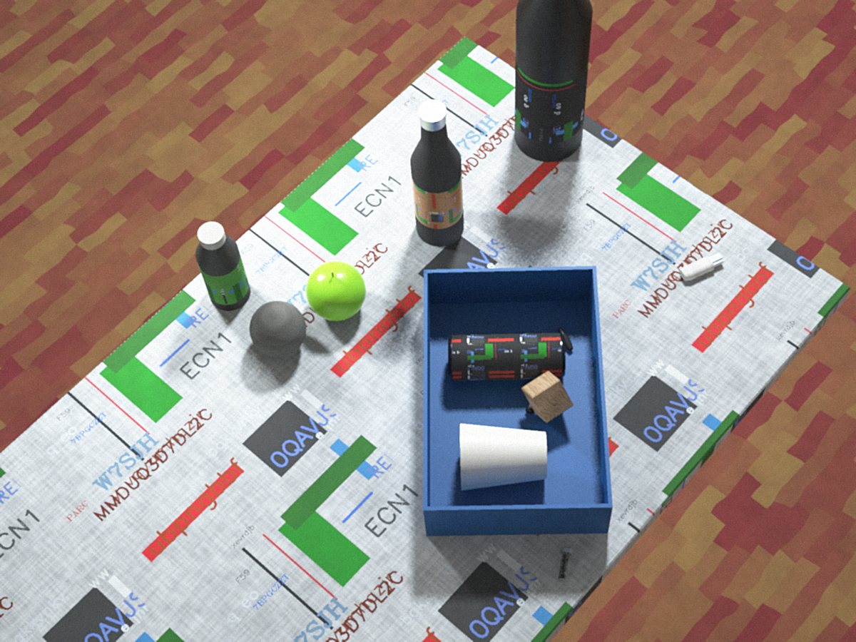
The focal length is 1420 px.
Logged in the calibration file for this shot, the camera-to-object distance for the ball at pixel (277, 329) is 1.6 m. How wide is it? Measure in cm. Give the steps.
Distance from the camera = 160.0 cm (given)
Edges: (258, 348), (297, 309)
Span in pixels = √((297 - 258)² + (348 - 309)²) = 55 px
True span = distance from the camera · span in pixels / focal length = 160.0 · 55 / 1420 = 6.2 cm
